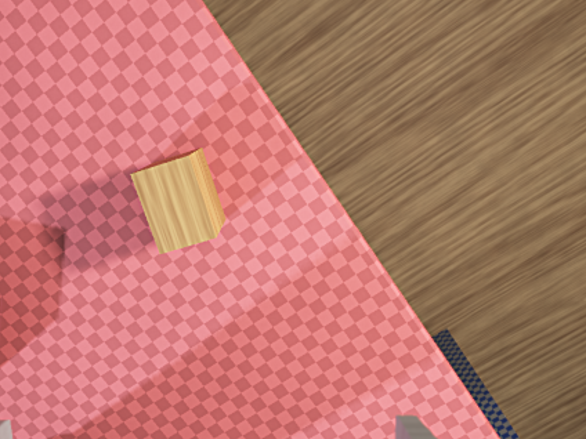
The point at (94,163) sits 353 millimetres from the camera.
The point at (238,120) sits 348 millimetres from the camera.
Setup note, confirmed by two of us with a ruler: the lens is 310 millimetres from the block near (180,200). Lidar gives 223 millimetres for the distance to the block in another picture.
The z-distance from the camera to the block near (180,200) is 310 millimetres.
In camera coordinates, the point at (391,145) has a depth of 1093 millimetres.
